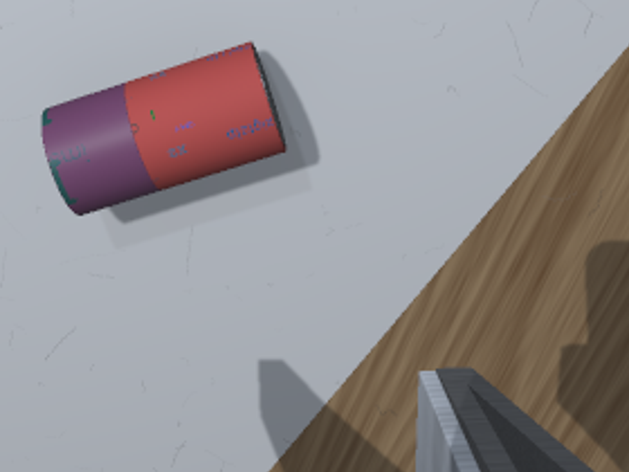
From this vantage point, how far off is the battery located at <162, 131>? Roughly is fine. 0.21 m
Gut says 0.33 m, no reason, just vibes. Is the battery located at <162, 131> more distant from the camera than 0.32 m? no
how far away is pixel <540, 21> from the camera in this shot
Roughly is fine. 0.23 m
